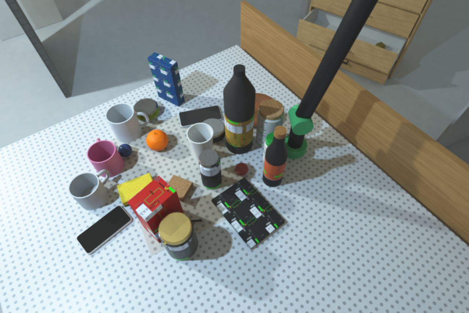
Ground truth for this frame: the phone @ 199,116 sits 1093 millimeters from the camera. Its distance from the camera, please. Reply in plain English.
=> The camera is 1093 millimeters from the phone @ 199,116.
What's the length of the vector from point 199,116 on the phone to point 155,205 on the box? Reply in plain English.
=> I get 448 millimeters.
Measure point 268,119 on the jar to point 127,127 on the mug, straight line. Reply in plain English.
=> 445 millimeters
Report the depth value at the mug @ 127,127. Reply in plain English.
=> It's 986 millimeters away.
